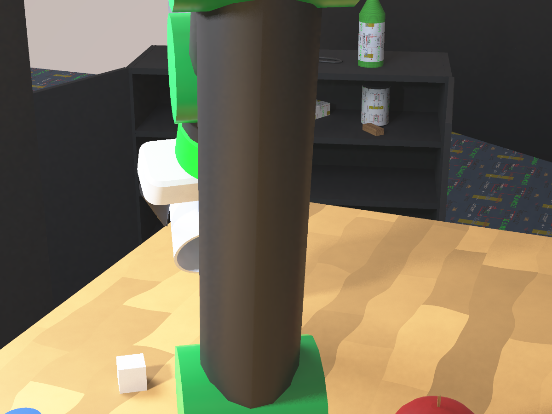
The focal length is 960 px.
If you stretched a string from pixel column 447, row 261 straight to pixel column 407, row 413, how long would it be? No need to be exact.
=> 18 inches.
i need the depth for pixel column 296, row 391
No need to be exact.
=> 26 inches.
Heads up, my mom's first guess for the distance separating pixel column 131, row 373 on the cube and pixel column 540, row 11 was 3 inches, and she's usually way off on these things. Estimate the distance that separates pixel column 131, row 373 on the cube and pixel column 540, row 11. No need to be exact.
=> 148 inches.
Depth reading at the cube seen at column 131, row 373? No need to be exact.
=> 37 inches.
